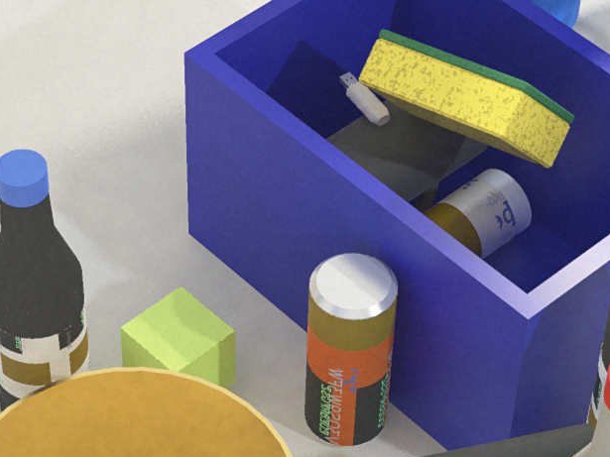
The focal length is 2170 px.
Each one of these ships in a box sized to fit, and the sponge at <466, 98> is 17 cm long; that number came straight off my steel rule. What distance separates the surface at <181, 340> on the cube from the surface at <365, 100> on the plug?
26 cm
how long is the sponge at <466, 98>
17 cm
